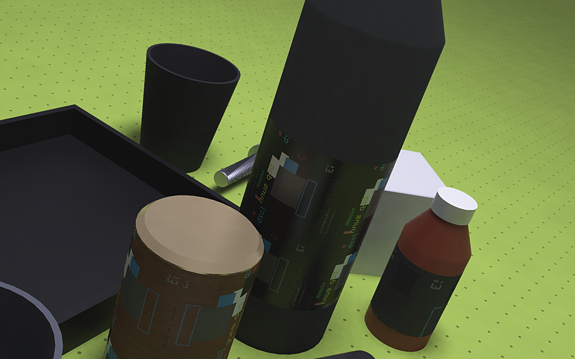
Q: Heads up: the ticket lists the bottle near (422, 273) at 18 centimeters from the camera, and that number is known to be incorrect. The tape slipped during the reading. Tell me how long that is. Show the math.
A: Distance from the camera ~ 53.1 cm
Edge pixels: (387, 345), (461, 191)
Size in the image = sqrt((461 - 387)**2 + (345 - 191)**2) = 171 px
Focal length ~ 720 px
Real size = distance from the camera * size in the image / focal length = 53.1 * 171 / 720 = 12.6 cm
